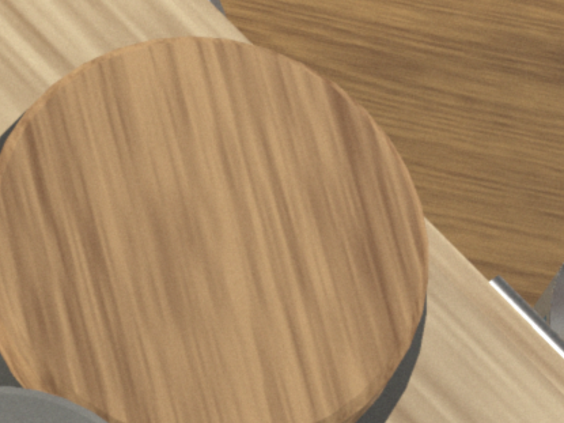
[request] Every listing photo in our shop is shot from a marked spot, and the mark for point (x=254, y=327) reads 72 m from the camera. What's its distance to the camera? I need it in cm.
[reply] That 72 m doesn't fit this picture. I'd estimate 72.5 cm.
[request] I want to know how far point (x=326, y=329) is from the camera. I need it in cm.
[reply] 72.7 cm
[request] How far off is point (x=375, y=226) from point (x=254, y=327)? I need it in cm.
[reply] 3.1 cm
